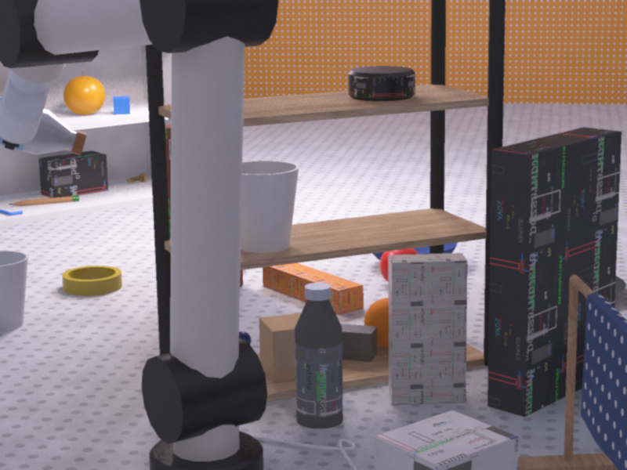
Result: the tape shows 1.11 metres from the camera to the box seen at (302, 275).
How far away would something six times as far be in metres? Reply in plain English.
That would be 6.66 metres.
